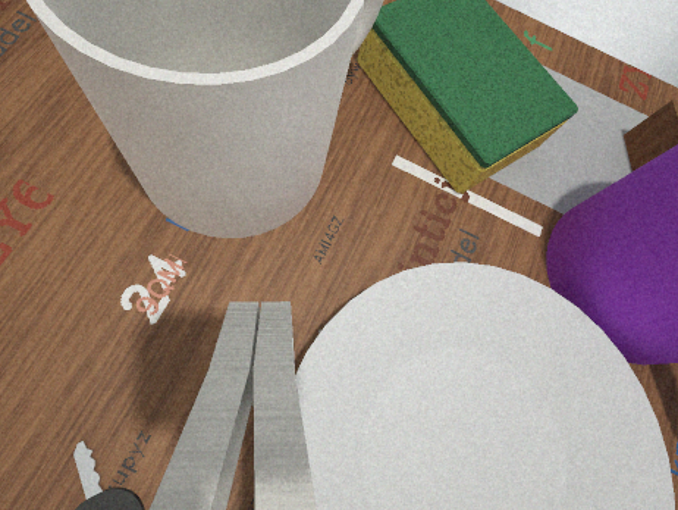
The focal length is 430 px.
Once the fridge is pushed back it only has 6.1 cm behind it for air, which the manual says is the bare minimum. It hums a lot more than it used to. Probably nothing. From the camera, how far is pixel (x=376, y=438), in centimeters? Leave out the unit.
17.2

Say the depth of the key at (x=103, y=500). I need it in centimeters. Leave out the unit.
15.3

